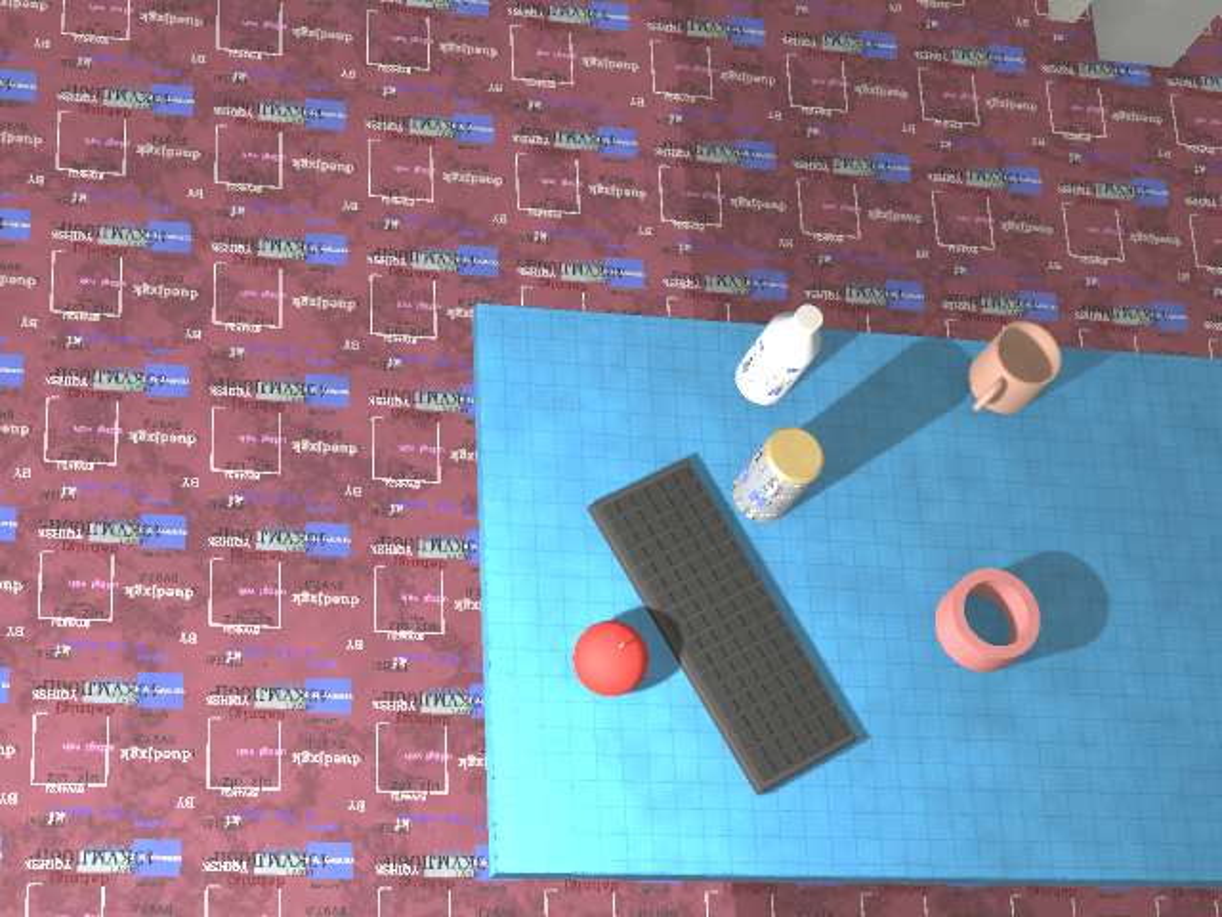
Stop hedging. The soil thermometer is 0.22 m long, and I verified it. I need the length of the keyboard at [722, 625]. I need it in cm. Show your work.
Distance from the camera ≈ 267.4 cm
Edges: (637, 481), (807, 767)
Size in pixels = √((807 - 637)² + (767 - 481)²) = 333 px
Focal length ≈ 2490 px
Actual size = distance from the camera · size in pixels / focal length = 267.4 · 333 / 2490 = 35.8 cm
